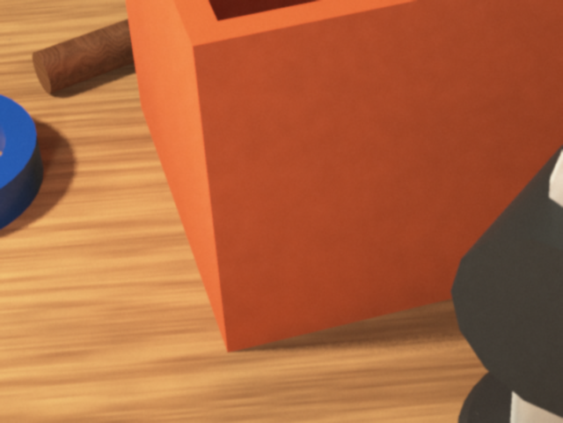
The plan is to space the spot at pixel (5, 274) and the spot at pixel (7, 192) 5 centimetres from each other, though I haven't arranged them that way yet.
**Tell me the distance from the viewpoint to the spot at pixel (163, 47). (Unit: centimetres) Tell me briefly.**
Looks like 66.3 centimetres.

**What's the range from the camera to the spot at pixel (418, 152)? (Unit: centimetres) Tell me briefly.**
About 63.5 centimetres from the camera.

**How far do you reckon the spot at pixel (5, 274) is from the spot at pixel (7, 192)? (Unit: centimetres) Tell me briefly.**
That's roughly 4.5 centimetres.

